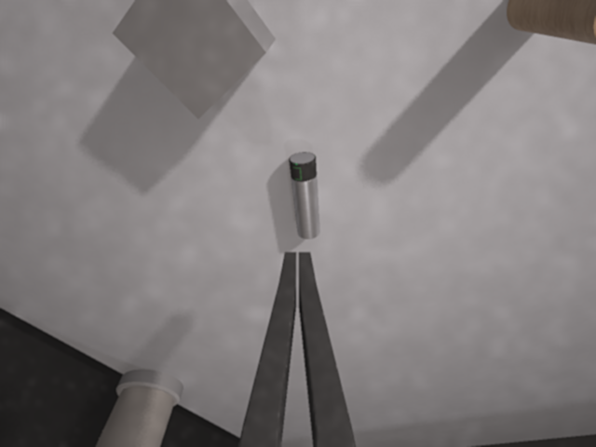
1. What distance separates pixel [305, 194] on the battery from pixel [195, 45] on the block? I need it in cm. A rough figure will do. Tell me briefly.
Just about 11 centimetres.
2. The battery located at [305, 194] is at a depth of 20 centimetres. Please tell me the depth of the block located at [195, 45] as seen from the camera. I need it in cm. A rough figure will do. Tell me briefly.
12 centimetres.
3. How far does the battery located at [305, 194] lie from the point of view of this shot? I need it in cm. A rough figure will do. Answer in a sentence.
I'll go with the given 20 centimetres.
